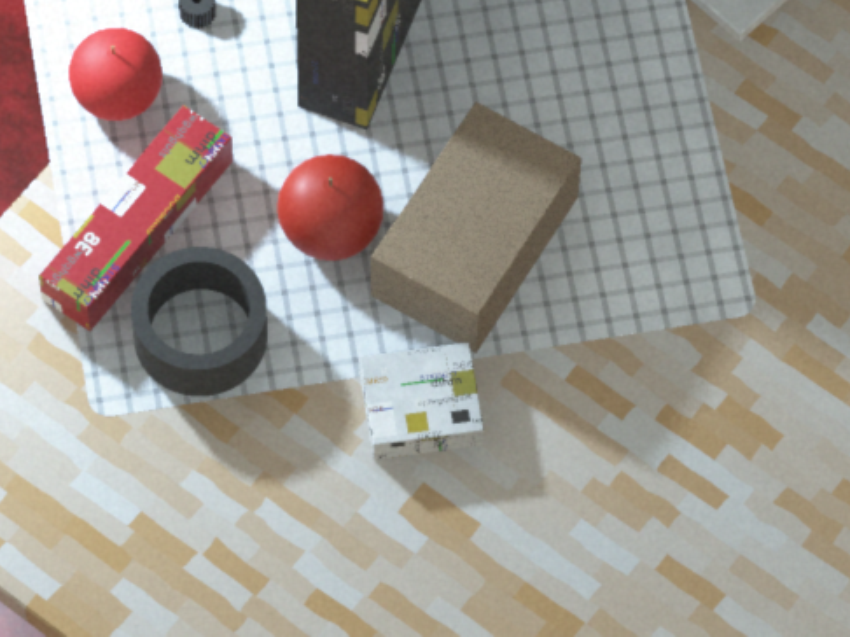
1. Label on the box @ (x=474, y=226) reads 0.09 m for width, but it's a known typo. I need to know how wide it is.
0.1 m
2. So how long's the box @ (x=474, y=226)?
0.17 m
